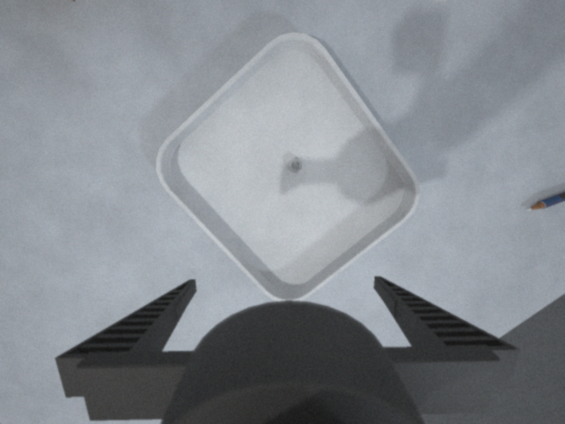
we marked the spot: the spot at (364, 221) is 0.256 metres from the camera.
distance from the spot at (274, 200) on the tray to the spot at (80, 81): 0.216 metres
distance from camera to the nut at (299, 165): 0.236 metres
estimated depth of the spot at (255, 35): 0.221 metres
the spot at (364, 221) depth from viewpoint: 0.256 metres
